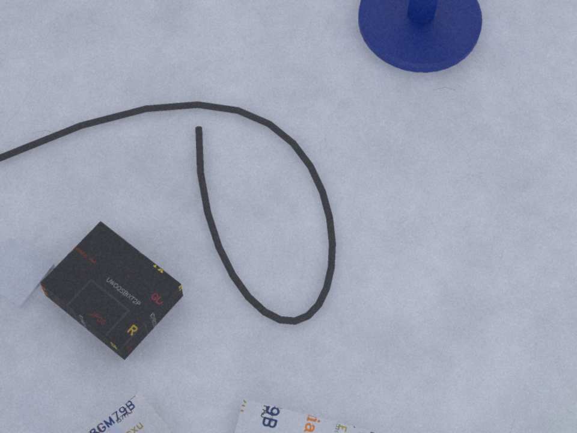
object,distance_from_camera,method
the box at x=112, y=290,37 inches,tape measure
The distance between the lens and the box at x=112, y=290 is 37 inches.
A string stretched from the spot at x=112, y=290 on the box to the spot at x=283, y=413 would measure 7 inches.
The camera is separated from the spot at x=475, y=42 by 43 inches.
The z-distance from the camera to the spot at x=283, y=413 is 36 inches.
